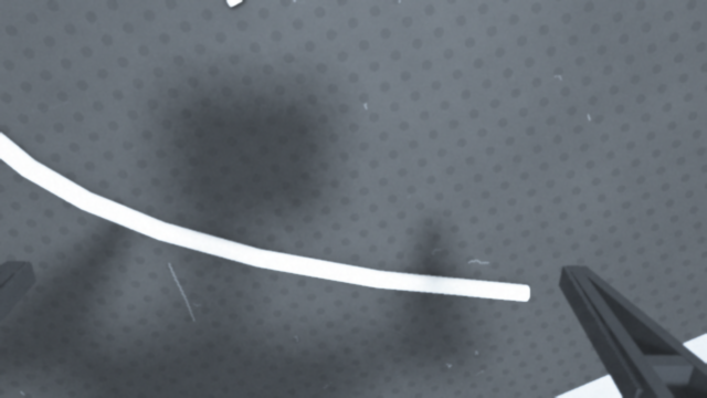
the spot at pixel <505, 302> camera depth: 25.8 centimetres.
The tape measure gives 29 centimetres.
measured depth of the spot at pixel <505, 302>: 29 centimetres.
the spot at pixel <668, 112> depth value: 25.2 centimetres.
